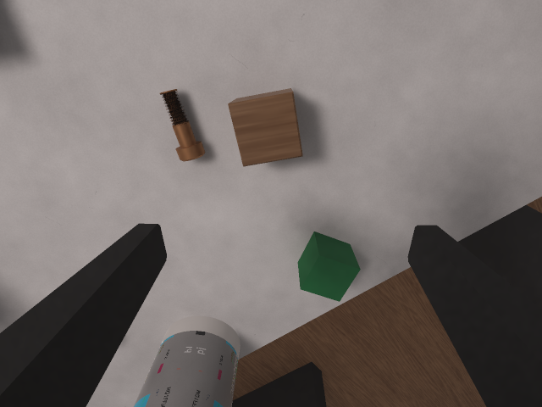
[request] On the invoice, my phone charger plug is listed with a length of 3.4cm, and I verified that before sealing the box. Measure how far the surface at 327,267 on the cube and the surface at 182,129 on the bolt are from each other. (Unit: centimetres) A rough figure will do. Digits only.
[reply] 12
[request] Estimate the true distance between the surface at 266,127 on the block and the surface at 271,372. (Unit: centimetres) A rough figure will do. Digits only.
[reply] 146
